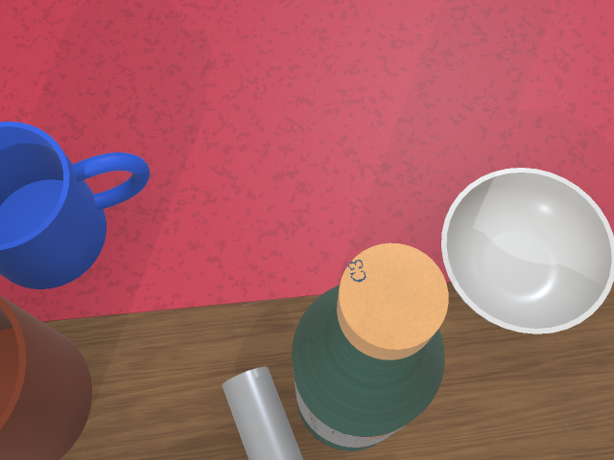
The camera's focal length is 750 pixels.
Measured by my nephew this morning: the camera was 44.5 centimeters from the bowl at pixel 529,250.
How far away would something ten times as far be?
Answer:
445 centimeters
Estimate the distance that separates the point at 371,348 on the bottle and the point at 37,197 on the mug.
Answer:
31.5 centimeters
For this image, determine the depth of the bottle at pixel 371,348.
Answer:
20.5 centimeters
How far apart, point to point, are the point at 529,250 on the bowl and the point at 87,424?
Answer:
27.4 centimeters
